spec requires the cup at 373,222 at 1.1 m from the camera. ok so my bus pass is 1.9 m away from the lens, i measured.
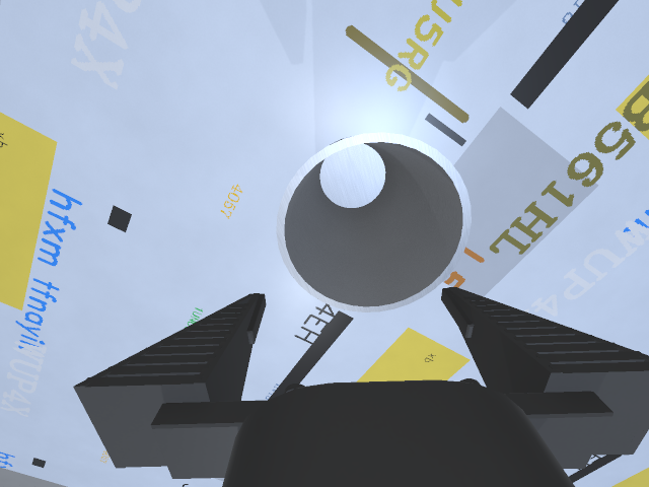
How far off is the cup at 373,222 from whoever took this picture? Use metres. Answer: 0.184 m
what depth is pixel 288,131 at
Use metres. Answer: 0.192 m
